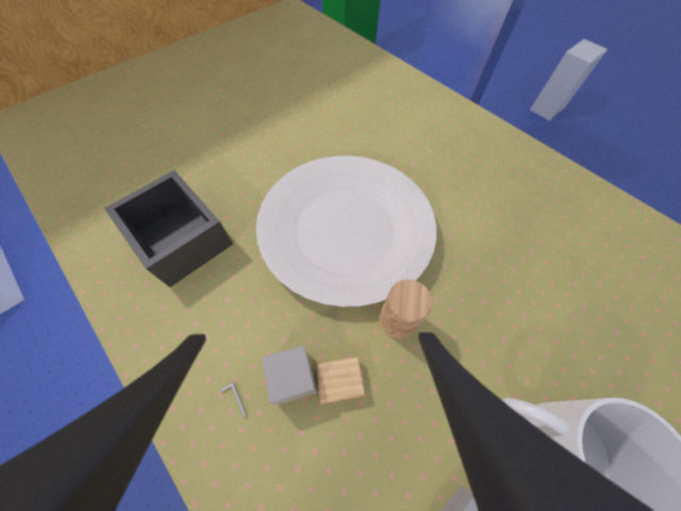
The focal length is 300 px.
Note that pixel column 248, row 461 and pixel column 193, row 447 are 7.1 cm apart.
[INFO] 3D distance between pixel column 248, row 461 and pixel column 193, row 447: 7.1 cm.
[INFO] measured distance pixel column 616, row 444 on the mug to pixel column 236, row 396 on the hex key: 46.2 cm.
